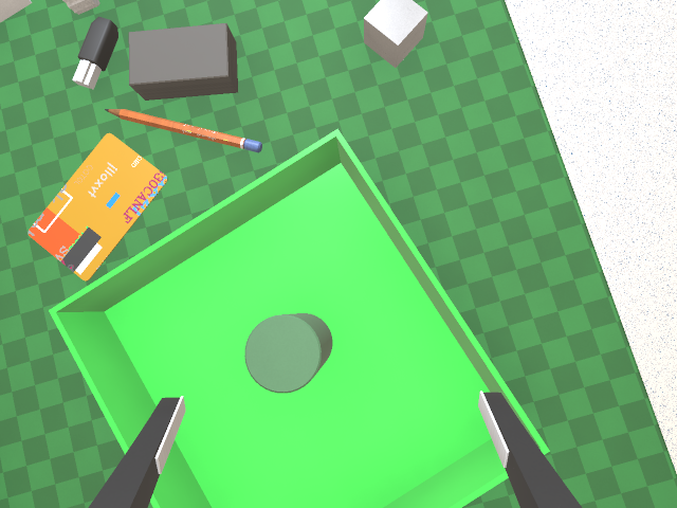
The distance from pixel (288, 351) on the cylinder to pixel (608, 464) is 8.1 inches.
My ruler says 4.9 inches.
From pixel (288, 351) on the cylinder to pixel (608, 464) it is 4.9 inches.
